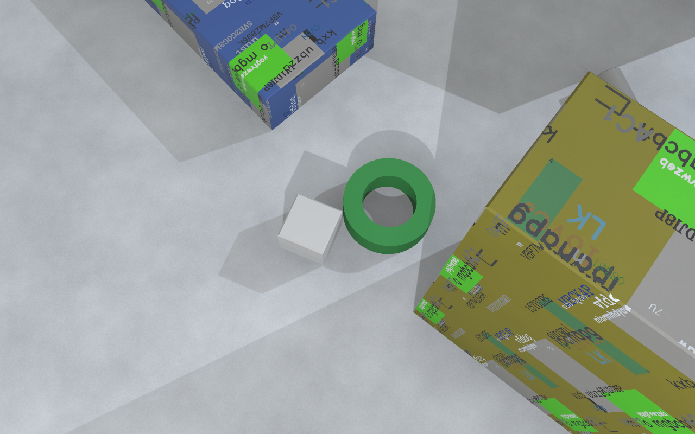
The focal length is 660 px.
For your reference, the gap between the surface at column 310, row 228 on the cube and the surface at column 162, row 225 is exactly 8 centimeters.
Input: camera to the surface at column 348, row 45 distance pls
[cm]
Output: 33.9 centimeters
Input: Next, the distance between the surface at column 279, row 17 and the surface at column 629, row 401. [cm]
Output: 23.6 centimeters
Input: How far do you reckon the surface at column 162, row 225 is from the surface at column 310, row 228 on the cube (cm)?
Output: 8 centimeters
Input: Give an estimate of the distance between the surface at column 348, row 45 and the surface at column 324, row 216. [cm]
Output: 9.3 centimeters
